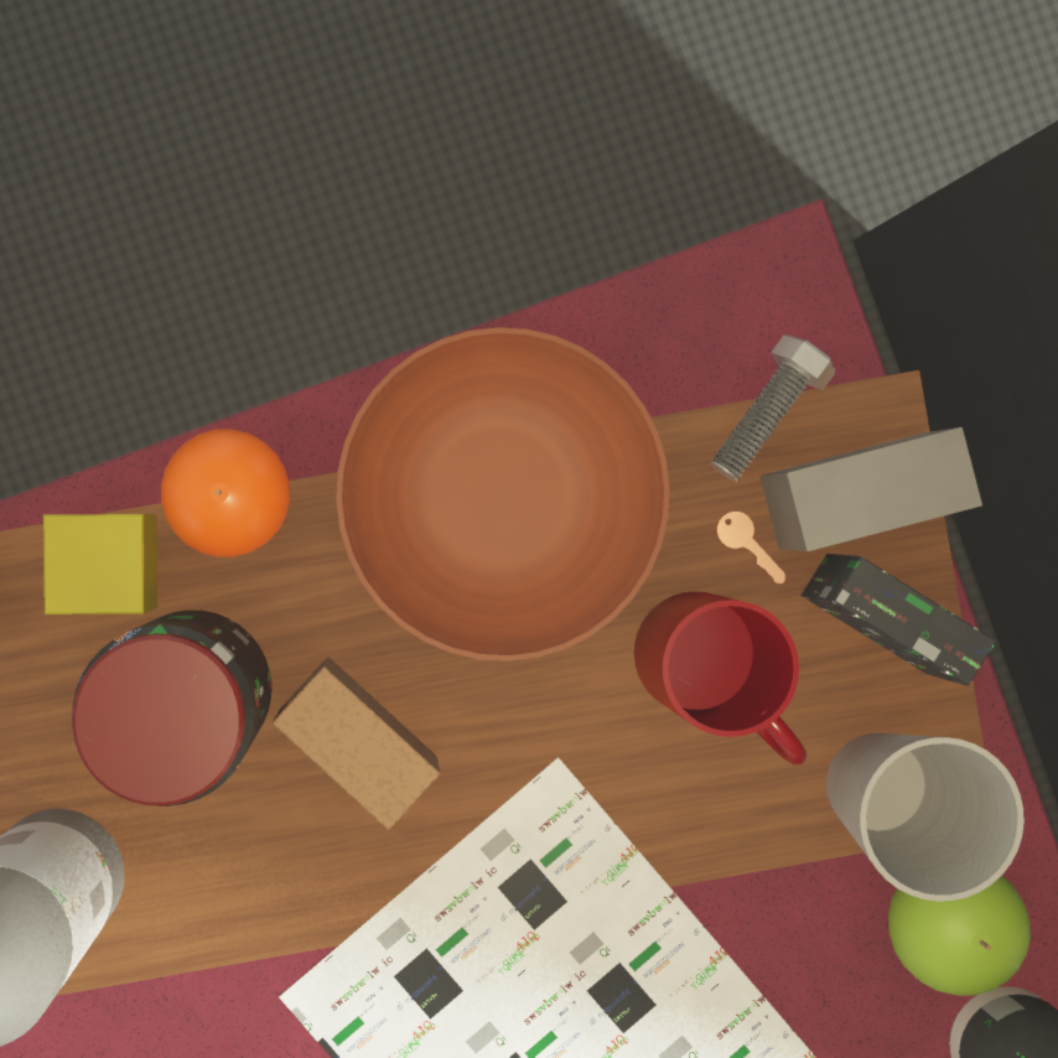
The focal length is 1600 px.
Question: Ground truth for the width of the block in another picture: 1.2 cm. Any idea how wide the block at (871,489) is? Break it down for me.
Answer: Depth ≈ 85.1 cm
Edge pixels: (860, 450), (882, 532)
Span in the image = √((882 - 860)² + (532 - 450)²) = 85 px
True span = depth × span in the image / focal length = 85.1 × 85 / 1600 = 4.5 cm
